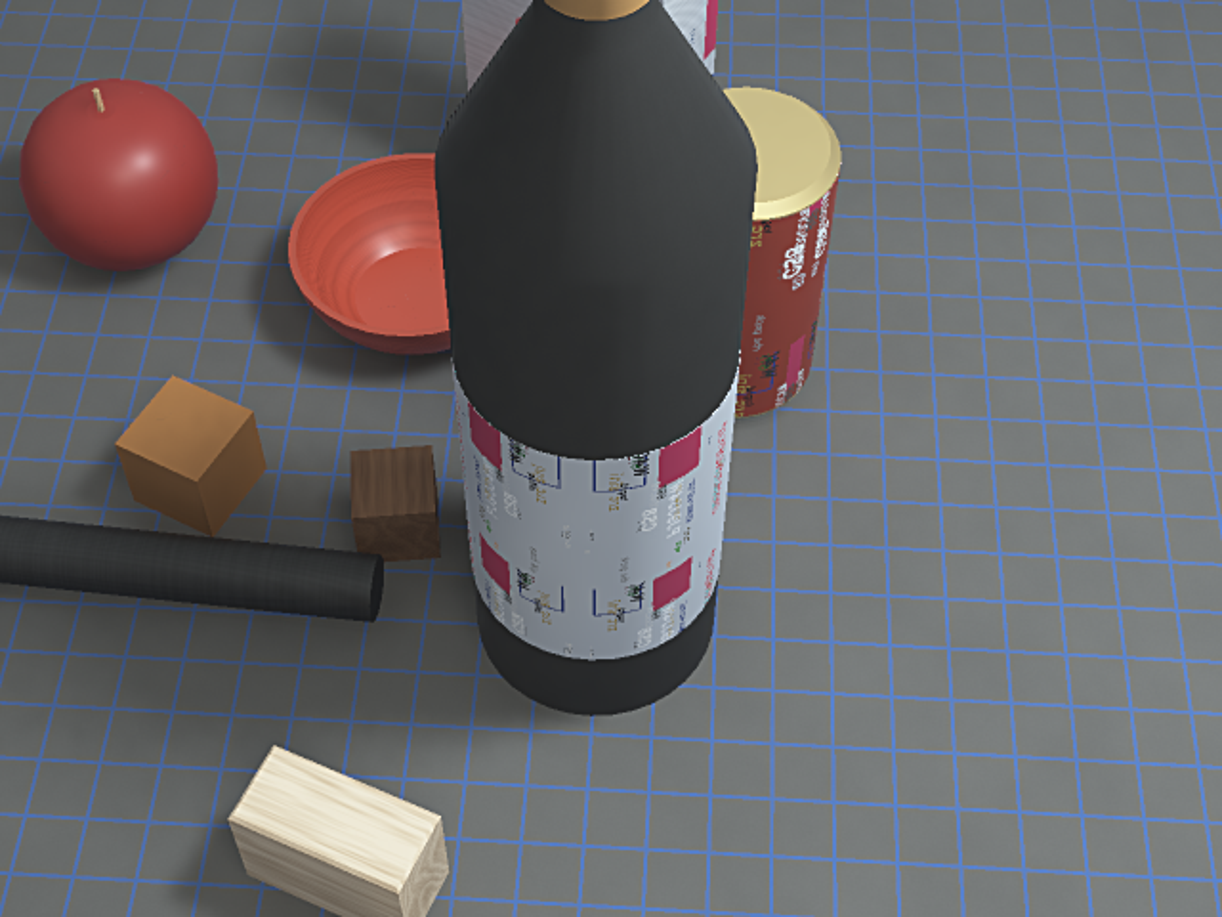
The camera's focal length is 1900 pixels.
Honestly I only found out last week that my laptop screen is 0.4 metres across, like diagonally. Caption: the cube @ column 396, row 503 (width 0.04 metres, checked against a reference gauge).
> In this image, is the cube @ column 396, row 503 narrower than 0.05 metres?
Yes.
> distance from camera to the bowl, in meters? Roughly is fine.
Roughly 1.05 metres.
